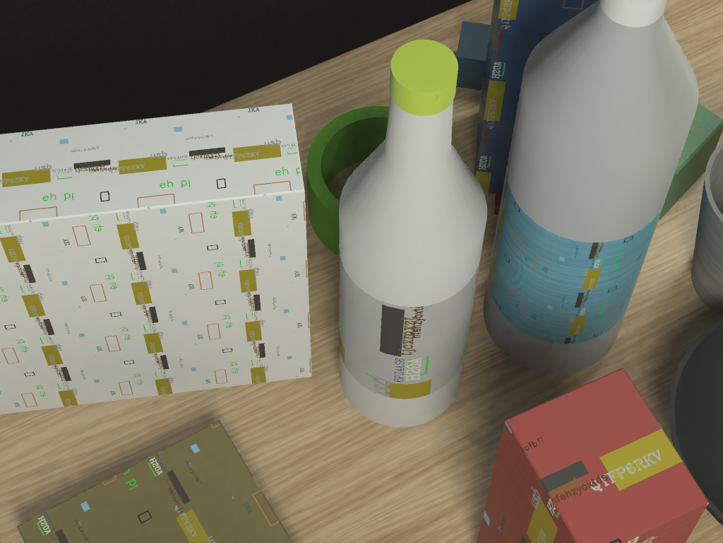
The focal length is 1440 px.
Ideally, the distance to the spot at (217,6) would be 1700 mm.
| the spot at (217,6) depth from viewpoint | 1390 mm |
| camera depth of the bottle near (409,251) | 712 mm |
